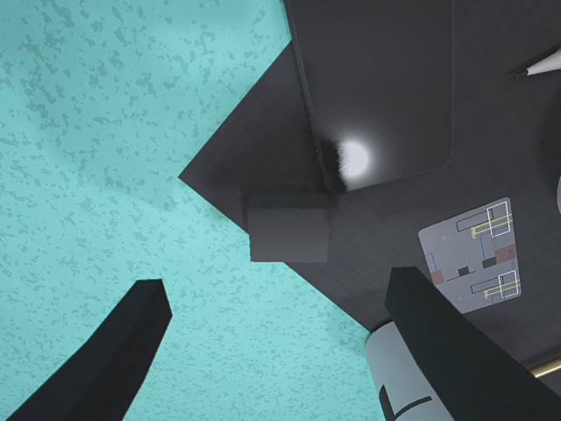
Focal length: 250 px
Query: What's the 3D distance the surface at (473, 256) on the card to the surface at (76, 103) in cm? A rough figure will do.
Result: I get 25 cm.
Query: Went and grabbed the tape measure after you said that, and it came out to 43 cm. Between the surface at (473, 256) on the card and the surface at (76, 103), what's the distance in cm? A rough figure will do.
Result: It's 43 cm, as stated.
